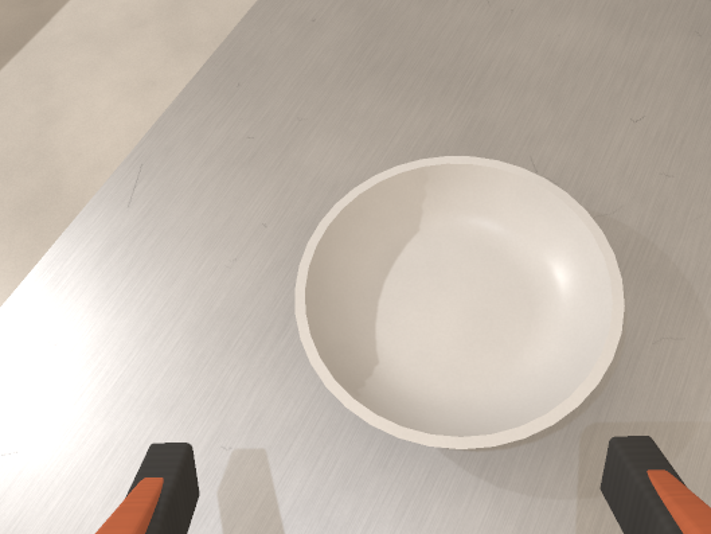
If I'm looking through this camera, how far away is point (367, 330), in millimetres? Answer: 177
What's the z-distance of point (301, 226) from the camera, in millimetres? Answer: 203
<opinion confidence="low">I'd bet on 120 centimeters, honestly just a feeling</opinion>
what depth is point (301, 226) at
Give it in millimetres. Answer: 203
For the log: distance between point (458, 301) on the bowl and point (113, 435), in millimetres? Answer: 111
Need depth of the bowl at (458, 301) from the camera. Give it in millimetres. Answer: 178
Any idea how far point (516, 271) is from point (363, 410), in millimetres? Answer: 66
